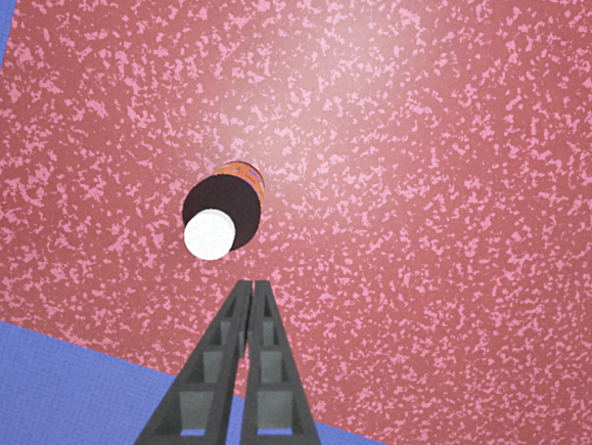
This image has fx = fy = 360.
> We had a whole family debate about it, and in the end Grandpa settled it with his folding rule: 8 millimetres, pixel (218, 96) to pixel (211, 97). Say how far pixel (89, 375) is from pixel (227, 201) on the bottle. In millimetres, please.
approximately 1296 millimetres
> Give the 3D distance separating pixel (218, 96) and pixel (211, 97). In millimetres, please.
8 millimetres
